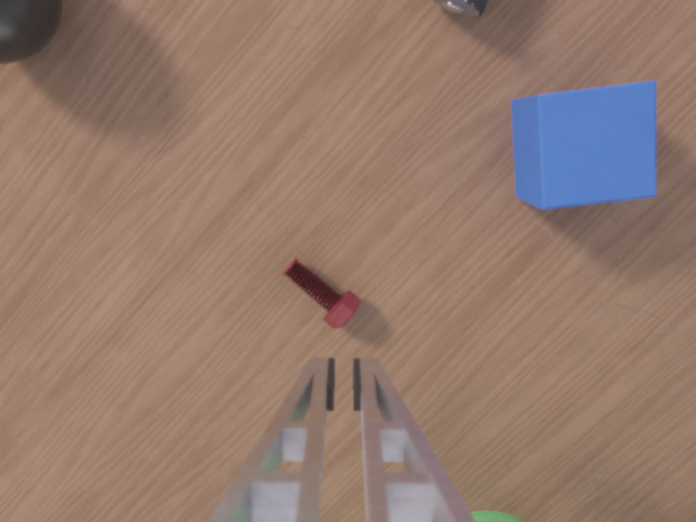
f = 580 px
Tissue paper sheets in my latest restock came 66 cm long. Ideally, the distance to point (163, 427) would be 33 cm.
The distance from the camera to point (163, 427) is 22 cm.
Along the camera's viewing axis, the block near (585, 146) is 16 cm out.
